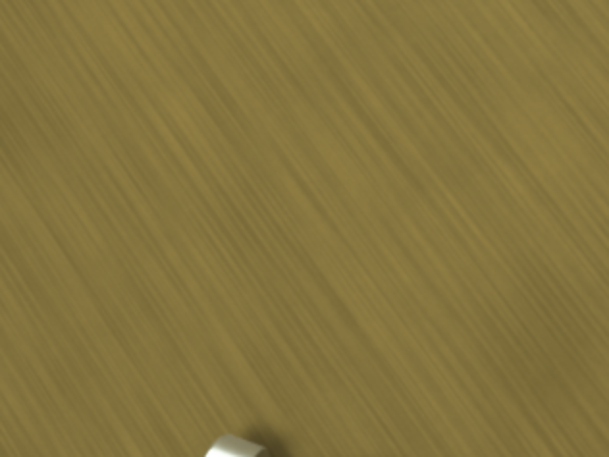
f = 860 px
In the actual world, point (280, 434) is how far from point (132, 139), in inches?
3in

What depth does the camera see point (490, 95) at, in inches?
7.2in

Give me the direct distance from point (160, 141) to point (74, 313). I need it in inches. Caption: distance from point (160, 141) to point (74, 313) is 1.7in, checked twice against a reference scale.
1.7in

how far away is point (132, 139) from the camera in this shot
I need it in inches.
7.8in

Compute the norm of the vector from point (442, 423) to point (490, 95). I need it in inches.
2.7in

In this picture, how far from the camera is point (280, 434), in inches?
7.2in

